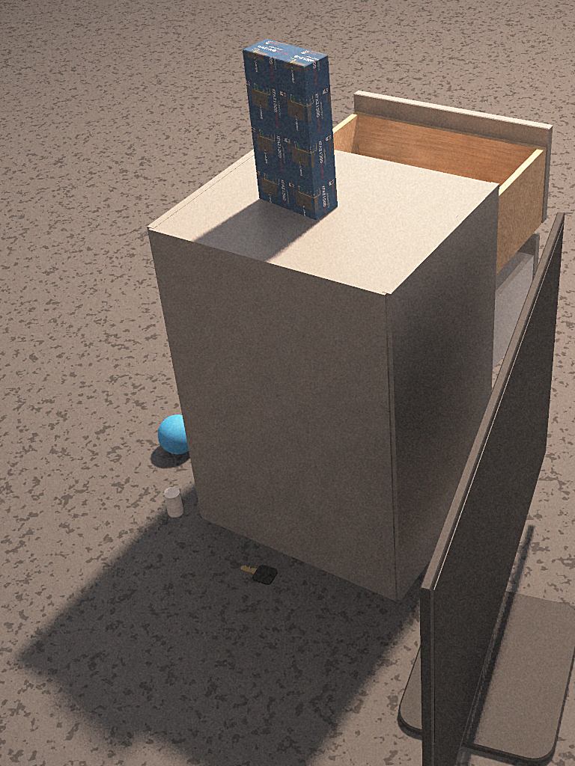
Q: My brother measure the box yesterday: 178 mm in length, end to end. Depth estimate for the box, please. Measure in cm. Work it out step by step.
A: Actual size ≈ 17.8 cm (your figure)
Endpoints: (284, 44), (295, 211)
Apparent size = √((295 − 284)² + (211 − 44)²) = 167 px
Focal length ≈ 1090 px
Distance = focal length × actual size / apparent size = 1090 × 17.8 / 167 = 116.2 cm
